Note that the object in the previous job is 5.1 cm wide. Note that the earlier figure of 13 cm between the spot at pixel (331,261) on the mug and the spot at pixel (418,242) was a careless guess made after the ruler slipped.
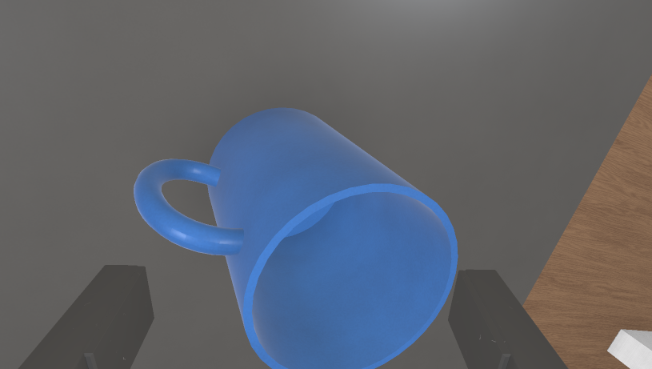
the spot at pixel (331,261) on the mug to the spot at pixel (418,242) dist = 6.3 cm
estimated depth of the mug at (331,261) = 23.1 cm
